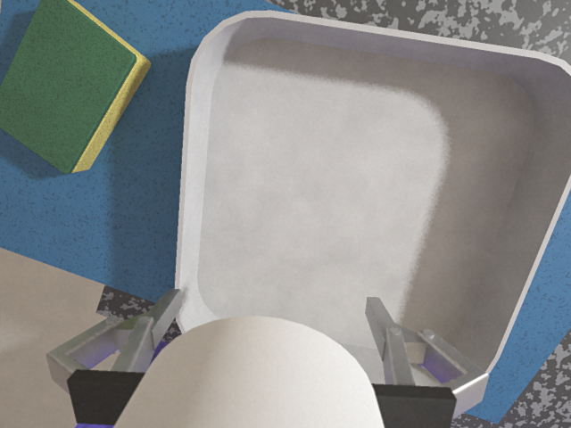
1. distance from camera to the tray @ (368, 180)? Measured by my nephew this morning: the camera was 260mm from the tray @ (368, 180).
260mm
